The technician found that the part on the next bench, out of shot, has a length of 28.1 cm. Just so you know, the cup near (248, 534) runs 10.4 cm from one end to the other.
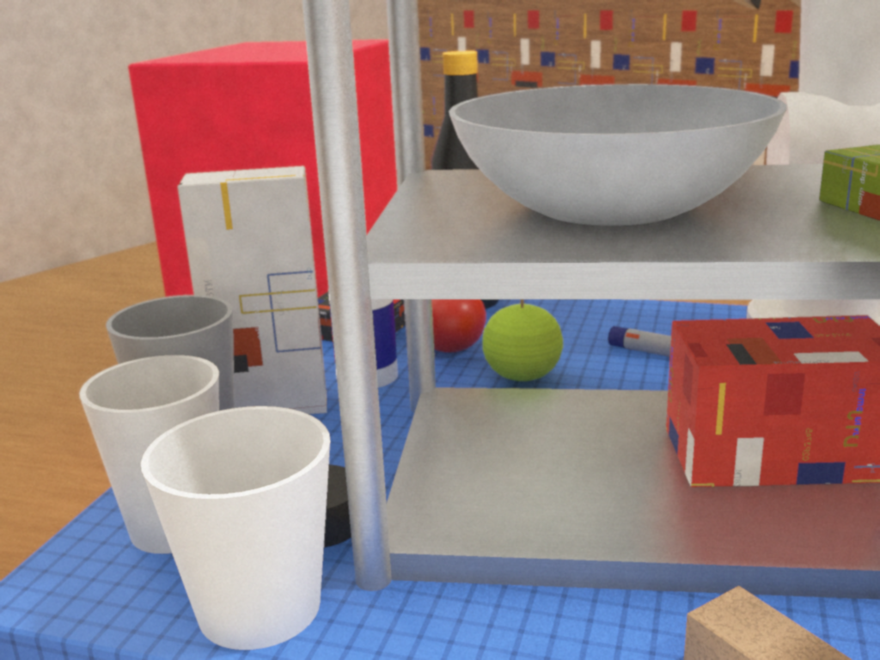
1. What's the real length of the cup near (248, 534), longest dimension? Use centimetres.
10.4 cm
